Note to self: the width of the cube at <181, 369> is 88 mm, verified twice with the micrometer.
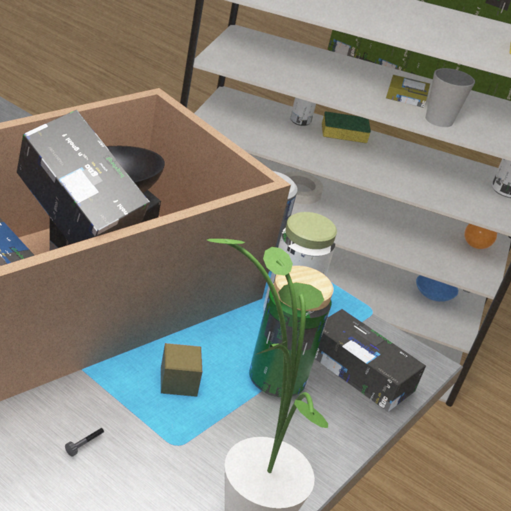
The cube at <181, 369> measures 88 mm across.
